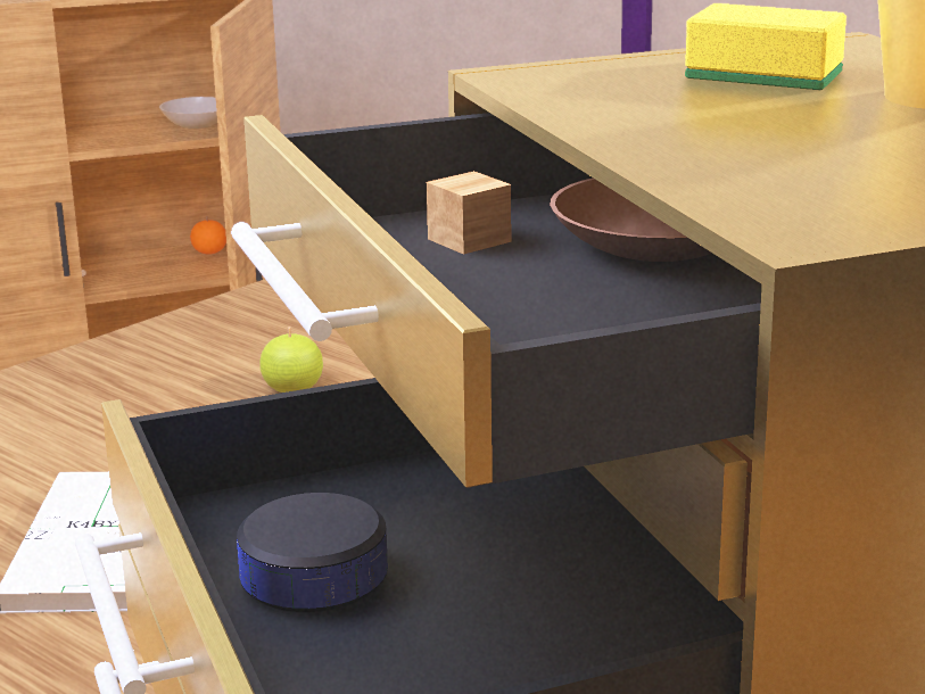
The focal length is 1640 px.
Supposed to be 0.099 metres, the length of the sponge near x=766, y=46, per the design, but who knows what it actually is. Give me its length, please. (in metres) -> 0.098
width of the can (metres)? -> 0.082
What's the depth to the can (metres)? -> 0.907
